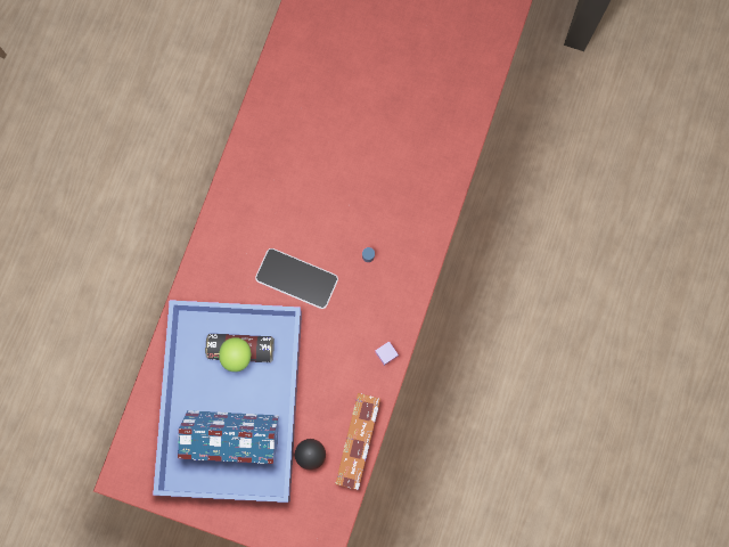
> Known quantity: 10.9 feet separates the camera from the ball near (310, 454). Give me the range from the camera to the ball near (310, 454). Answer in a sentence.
That's 10.9 feet.
